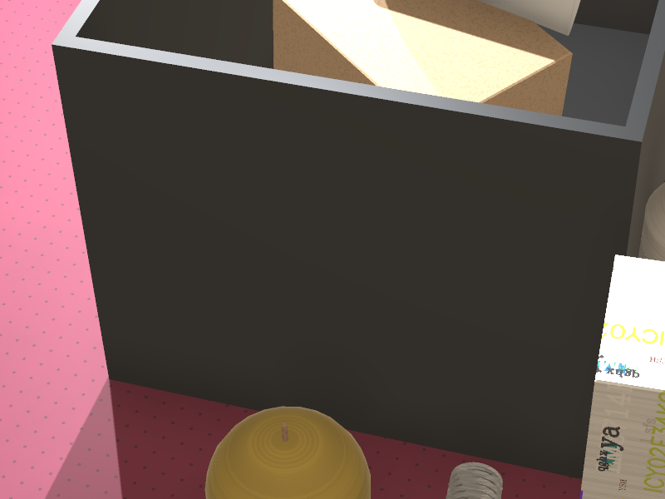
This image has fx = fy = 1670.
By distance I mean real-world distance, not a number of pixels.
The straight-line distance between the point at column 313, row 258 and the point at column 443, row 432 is 12.3 centimeters.
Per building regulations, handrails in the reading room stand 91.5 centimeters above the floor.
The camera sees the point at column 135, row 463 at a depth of 84.7 centimeters.
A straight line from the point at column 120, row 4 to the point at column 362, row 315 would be 18.6 centimeters long.
